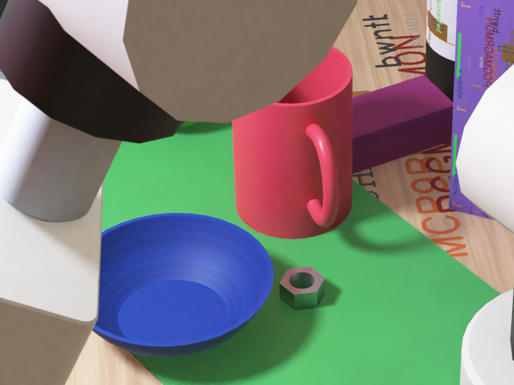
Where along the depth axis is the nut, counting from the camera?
Approximately 121 centimetres.

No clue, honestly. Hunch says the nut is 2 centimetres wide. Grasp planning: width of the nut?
Approximately 3 centimetres.

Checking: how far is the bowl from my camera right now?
Approximately 124 centimetres.

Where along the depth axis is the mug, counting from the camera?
Approximately 124 centimetres.

